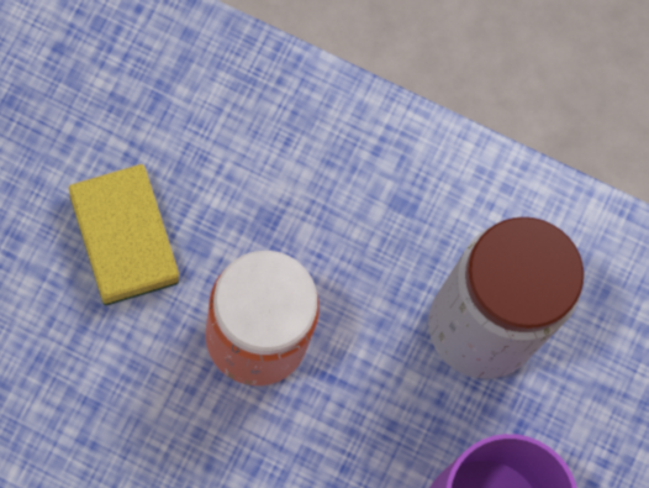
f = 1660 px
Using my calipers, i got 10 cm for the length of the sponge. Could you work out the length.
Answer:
10 cm
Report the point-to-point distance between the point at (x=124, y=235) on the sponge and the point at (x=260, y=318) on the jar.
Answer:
16.3 cm
